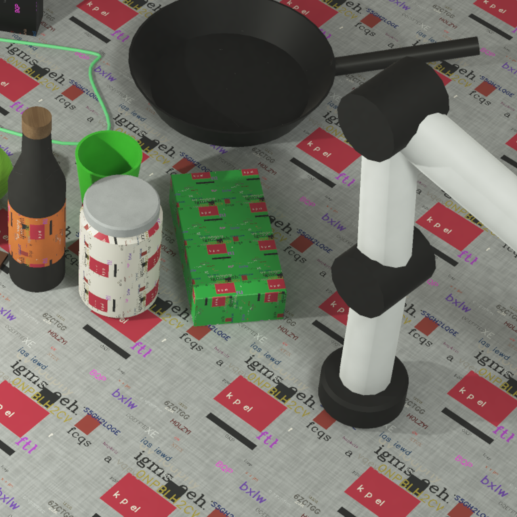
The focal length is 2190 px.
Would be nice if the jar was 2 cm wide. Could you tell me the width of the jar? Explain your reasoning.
Distance from the camera ≈ 225.5 cm
Edges: (79, 245), (161, 246)
Apparent span = sqrt((161 - 79)^2 + (246 - 245)^2) = 82 px
Real span = distance from the camera * apparent span / focal length = 225.5 * 82 / 2190 = 8.4 cm
